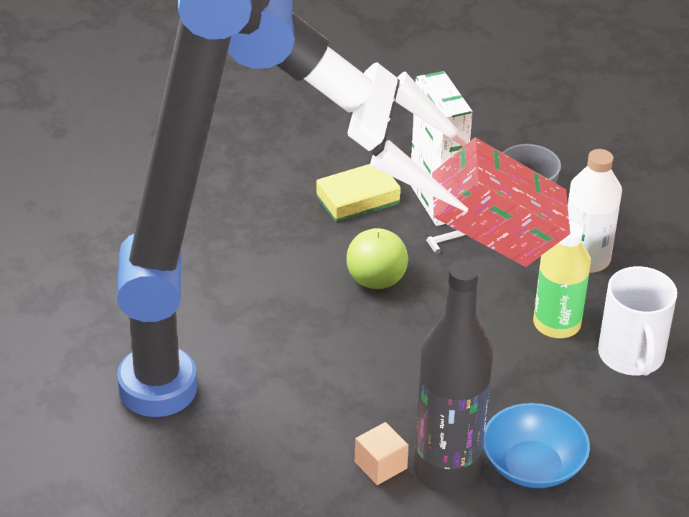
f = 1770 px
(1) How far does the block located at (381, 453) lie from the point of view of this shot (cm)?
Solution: about 196 centimetres
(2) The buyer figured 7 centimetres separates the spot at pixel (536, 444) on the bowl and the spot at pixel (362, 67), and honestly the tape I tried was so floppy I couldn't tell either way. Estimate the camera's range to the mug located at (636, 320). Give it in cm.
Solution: about 206 centimetres
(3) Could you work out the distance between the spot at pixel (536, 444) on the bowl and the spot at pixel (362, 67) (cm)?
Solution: about 75 centimetres
